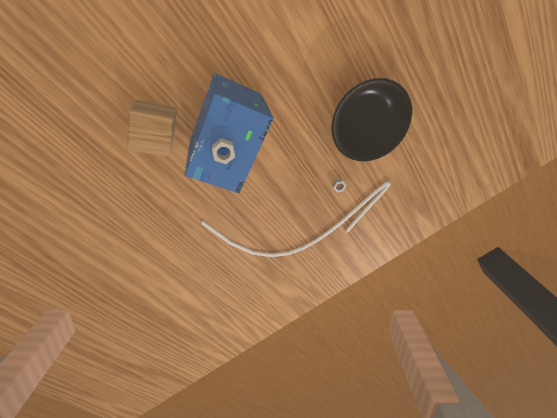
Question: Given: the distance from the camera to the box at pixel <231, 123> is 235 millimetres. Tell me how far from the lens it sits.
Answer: 235 millimetres.

